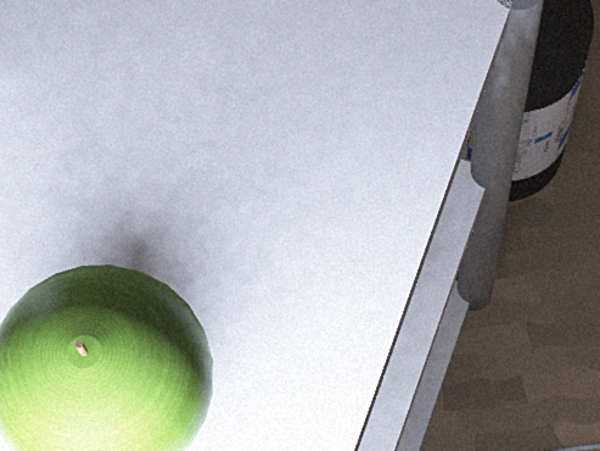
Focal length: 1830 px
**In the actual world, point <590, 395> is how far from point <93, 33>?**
490 millimeters

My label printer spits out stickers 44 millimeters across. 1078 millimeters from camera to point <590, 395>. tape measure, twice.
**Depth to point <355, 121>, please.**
678 millimeters

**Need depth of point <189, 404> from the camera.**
596 millimeters

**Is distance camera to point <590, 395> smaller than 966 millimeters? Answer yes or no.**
No

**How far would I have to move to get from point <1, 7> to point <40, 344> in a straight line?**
167 millimeters

